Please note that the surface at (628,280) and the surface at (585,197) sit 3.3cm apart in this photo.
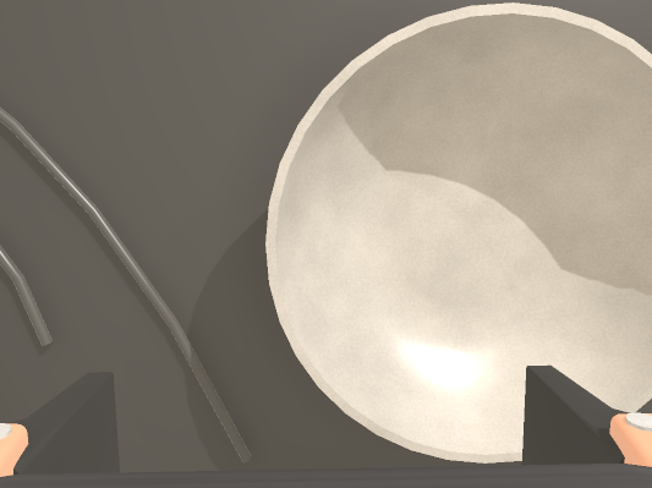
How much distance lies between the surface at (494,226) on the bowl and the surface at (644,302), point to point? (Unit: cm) ~5.6cm.
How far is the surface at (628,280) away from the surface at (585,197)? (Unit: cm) 3.3cm.
